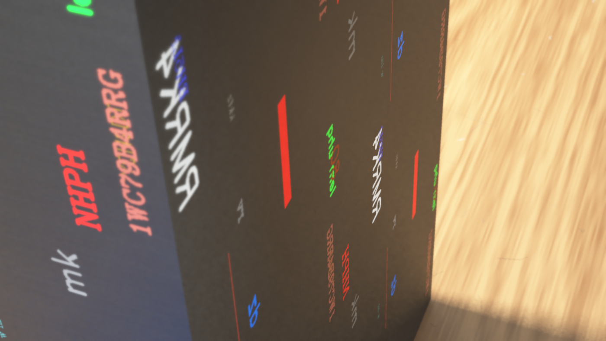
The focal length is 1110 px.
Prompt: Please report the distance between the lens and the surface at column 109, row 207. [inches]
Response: 7.9 inches.

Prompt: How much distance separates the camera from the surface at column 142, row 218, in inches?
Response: 7.9 inches.

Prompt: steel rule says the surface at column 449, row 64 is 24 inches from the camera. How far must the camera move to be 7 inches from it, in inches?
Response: 17 inches.

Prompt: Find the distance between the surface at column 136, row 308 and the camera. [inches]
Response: 8.8 inches.

